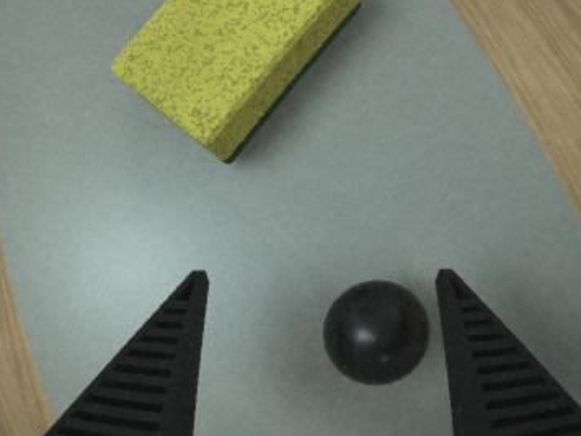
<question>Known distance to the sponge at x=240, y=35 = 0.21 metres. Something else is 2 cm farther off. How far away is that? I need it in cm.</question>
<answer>23 cm</answer>
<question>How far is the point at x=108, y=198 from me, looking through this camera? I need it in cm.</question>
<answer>25.2 cm</answer>
